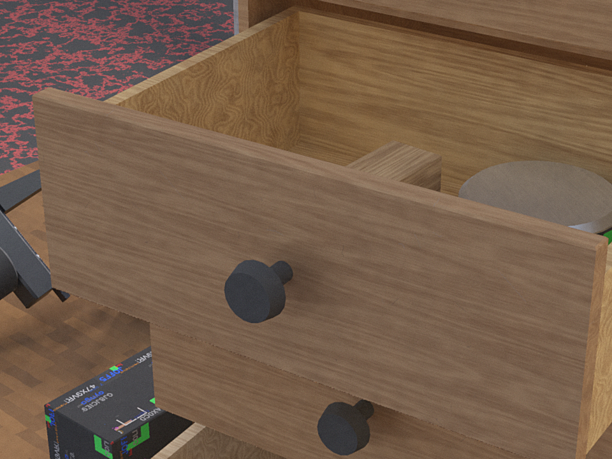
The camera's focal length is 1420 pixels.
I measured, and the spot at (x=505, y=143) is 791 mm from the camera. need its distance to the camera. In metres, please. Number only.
0.791
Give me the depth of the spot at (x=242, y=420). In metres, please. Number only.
0.791
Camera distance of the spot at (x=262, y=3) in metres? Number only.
0.823
